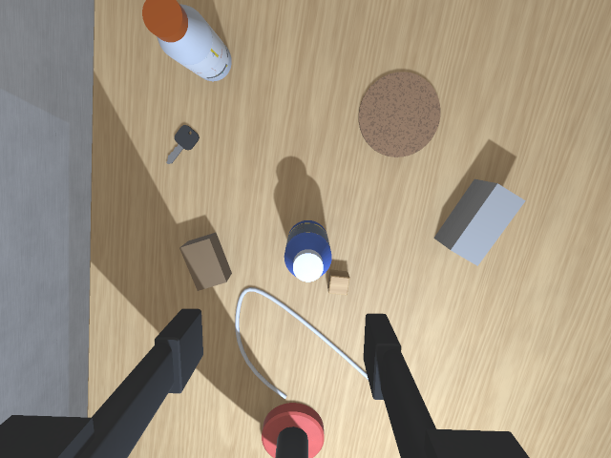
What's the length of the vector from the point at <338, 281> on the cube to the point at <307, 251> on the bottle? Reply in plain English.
10.4 cm or so.
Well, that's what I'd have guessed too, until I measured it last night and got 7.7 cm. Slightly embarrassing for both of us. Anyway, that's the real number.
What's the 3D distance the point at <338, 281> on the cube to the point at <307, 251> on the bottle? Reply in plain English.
I get 7.7 cm.
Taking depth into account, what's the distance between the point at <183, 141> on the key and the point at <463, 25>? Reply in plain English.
Straight line: 25.3 cm.
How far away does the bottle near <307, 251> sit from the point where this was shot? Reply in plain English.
The depth is 25 cm.
